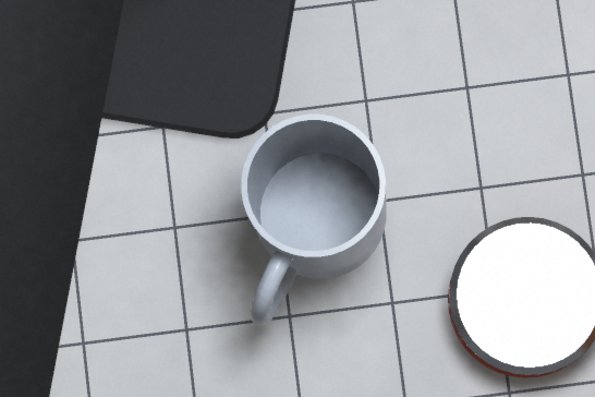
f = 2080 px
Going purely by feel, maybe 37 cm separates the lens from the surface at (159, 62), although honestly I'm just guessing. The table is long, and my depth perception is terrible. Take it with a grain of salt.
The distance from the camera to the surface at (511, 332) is 110.3 cm.
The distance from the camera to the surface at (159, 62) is 115.8 cm.
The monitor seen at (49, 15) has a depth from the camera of 90.2 cm.
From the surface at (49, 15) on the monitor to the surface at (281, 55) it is 27.2 cm.
